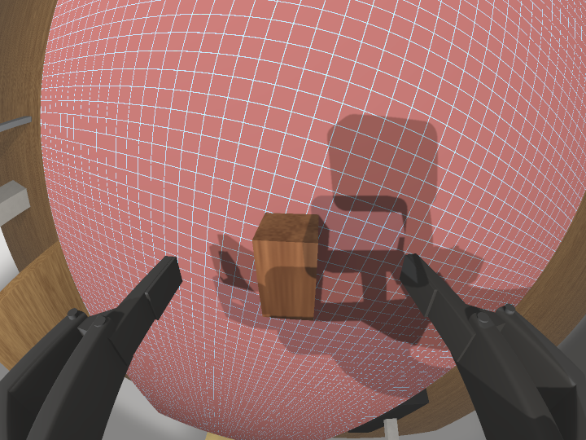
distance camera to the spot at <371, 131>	108 mm
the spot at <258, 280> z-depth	120 mm
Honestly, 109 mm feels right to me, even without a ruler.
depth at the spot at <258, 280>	120 mm
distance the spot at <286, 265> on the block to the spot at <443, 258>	108 mm
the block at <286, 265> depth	113 mm
